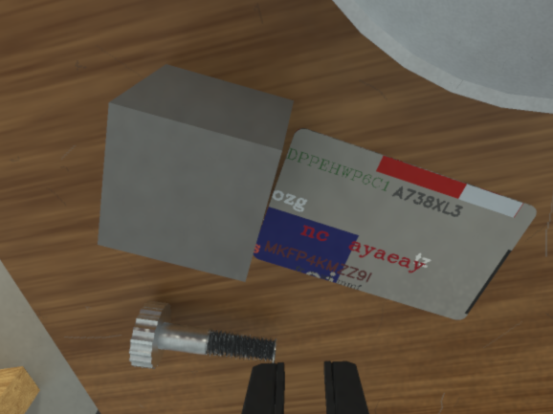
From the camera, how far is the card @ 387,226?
It's roughly 0.155 m from the lens.
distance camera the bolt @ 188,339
0.171 m, roughly.
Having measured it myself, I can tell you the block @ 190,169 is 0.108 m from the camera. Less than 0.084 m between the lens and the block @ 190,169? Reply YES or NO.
NO
